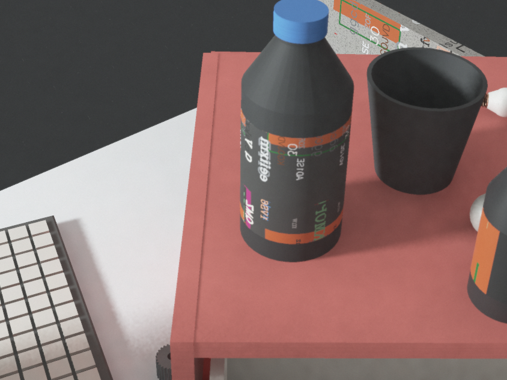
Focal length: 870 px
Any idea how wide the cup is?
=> 7 cm
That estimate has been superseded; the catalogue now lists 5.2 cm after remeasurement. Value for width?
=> 5.2 cm
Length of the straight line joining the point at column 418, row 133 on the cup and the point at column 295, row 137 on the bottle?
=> 8 cm
